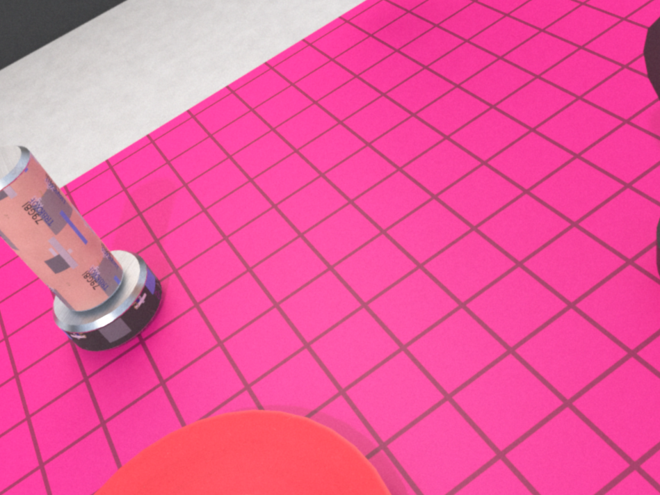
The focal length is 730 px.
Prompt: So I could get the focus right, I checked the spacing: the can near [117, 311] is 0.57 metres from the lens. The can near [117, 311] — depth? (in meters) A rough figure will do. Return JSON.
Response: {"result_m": 0.57}

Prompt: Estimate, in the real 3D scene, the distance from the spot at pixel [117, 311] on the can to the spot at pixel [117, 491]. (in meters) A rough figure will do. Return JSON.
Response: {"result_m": 0.15}

